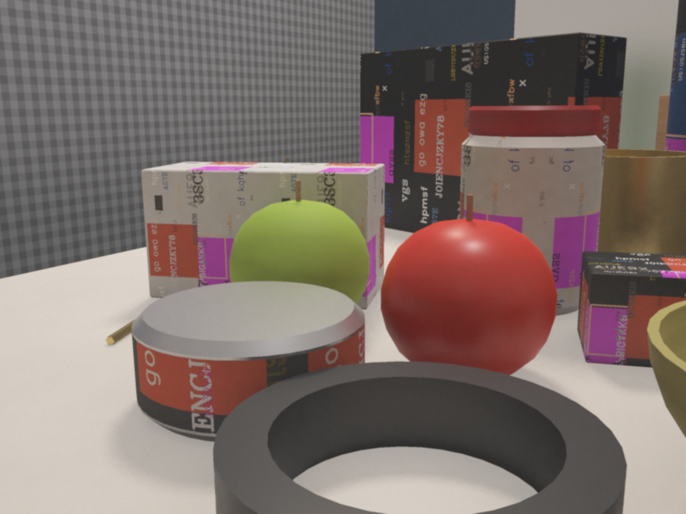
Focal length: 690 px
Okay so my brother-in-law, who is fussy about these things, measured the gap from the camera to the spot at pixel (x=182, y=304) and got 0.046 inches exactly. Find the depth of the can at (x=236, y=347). Somewhere near 8.5 inches.
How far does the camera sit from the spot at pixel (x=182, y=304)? I think there's been a mix-up: it looks like 10.2 inches, not 0.046 inches.
